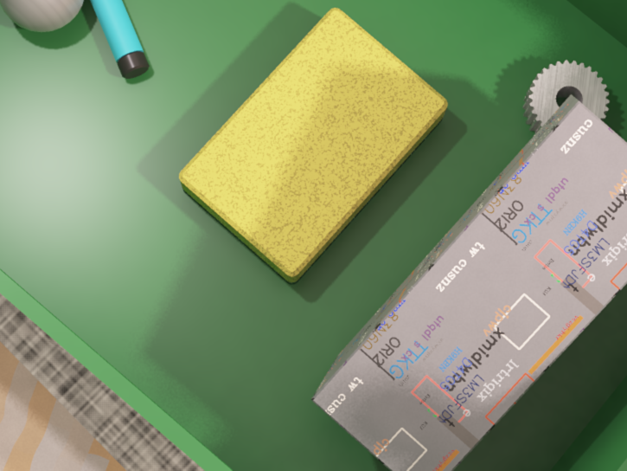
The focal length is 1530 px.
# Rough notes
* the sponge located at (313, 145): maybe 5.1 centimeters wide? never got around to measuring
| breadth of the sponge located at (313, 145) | 7.6 centimeters. |
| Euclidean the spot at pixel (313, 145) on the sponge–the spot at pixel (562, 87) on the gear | 12.6 centimeters. |
